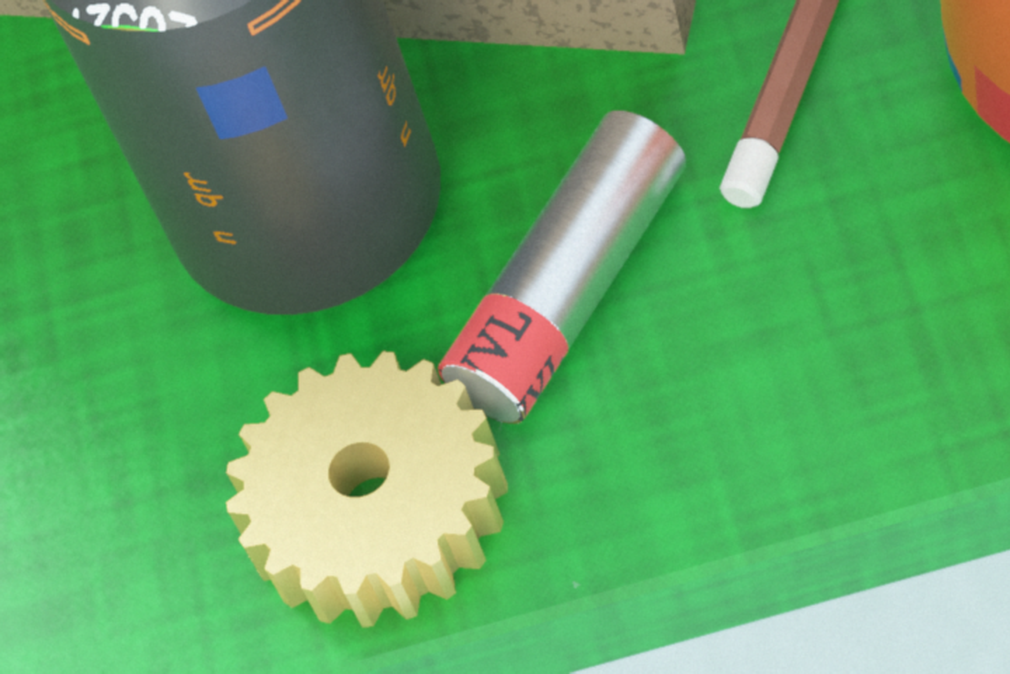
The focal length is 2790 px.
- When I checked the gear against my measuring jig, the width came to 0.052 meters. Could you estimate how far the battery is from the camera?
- Roughly 0.542 meters
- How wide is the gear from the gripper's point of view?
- 0.052 meters
